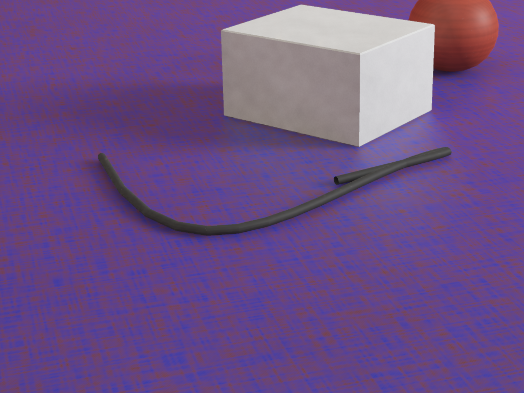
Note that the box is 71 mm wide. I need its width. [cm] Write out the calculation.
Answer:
Physical size ≈ 7.1 cm (given)
No estimate is needed, so the answer is 7.1 cm.
